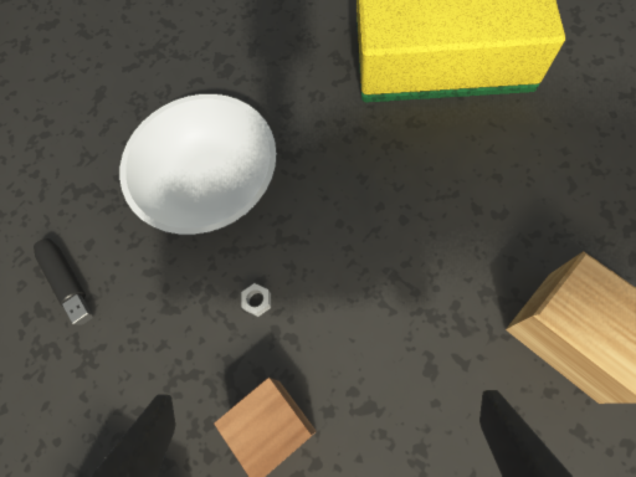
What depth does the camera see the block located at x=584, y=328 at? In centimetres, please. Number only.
17

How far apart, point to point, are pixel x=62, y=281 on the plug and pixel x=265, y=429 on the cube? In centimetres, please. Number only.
12.5

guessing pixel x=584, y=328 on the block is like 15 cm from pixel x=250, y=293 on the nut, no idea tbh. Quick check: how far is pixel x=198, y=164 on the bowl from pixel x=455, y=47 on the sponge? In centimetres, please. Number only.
14.3

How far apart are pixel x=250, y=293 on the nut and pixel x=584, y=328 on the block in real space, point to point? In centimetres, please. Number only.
14.1

